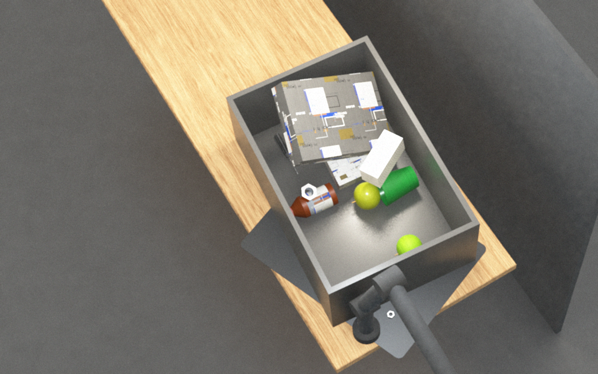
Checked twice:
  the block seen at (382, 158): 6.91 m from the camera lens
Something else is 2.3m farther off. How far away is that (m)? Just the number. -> 9.21
